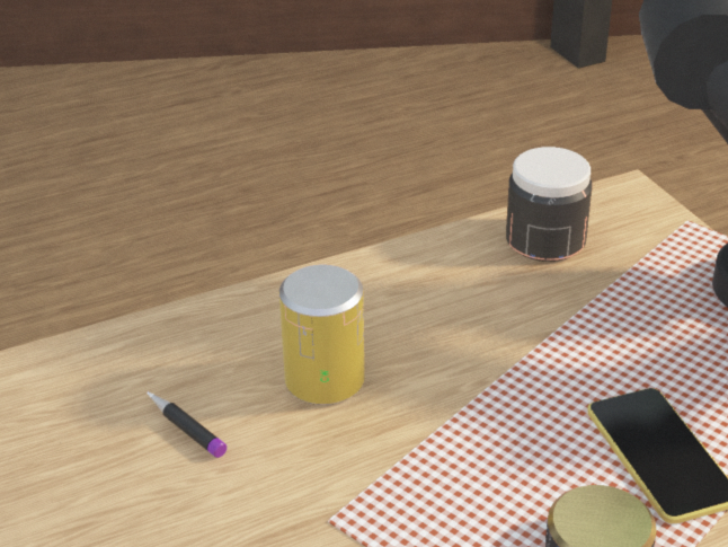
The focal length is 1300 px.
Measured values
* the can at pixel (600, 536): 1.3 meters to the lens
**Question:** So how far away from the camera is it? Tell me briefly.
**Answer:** That's given as 1.3 meters.

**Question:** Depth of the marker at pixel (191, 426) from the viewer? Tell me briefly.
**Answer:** That's 1.484 meters.

